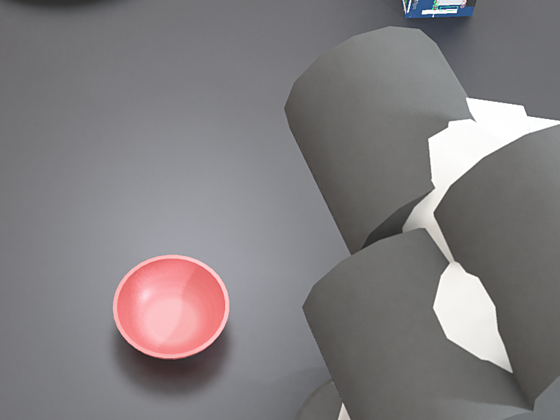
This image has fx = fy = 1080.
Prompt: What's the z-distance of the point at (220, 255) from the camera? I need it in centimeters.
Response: 88 cm

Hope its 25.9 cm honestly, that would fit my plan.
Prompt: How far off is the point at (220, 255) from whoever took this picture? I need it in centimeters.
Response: 88 cm

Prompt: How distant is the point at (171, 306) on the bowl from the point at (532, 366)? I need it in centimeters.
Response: 36.8 cm

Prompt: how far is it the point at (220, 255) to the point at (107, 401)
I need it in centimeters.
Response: 15.3 cm

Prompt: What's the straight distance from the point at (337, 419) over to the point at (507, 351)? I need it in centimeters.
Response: 23.3 cm

